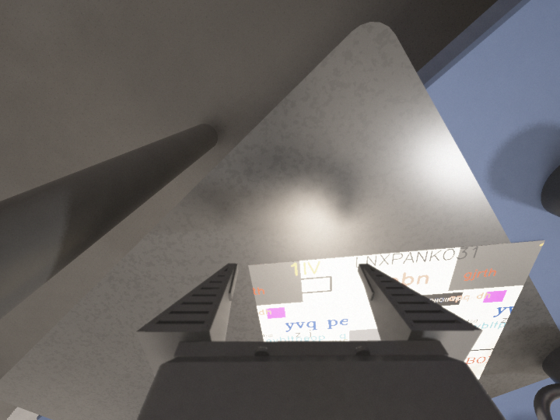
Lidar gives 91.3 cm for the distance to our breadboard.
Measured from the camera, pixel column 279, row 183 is 14.5 cm away.
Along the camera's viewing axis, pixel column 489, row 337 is 21 cm out.
